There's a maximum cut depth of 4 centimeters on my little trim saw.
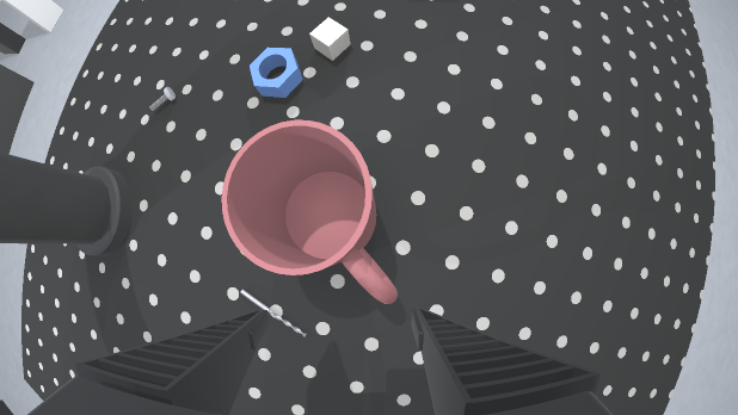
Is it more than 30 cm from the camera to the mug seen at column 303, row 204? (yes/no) No
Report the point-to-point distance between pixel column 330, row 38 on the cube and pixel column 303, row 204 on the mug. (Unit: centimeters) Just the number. 13.8
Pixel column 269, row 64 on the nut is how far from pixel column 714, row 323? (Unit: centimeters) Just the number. 178.9
